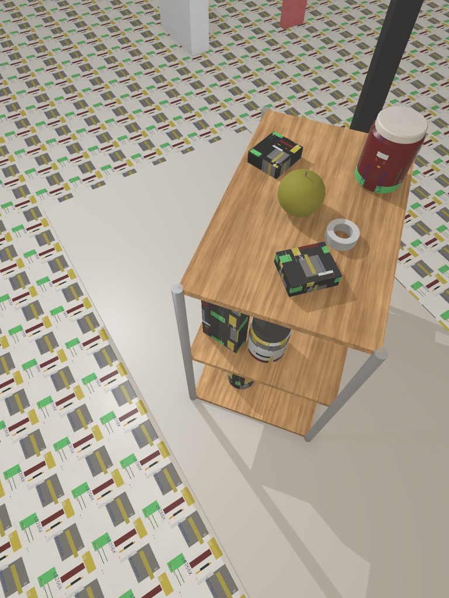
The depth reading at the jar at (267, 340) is 764 mm.
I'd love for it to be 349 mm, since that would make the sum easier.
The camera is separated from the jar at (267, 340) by 764 mm.
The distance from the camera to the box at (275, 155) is 753 mm.
